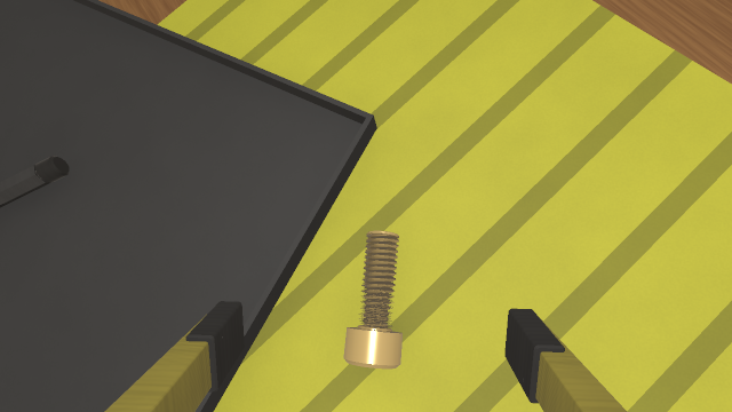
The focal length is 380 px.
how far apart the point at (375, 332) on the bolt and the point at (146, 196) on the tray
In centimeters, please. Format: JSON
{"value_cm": 11.5}
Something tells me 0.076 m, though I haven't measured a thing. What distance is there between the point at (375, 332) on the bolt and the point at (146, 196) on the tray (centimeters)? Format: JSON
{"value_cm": 11.5}
